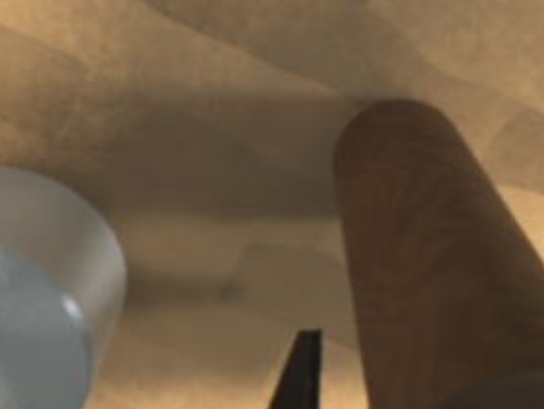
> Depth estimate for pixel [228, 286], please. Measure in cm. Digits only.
15.9
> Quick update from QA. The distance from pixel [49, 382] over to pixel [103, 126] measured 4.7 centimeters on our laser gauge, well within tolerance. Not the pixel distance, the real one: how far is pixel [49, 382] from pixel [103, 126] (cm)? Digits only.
4.7
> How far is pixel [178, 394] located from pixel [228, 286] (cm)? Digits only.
3
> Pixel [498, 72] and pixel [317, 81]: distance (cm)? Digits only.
3.6
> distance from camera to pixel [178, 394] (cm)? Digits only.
17
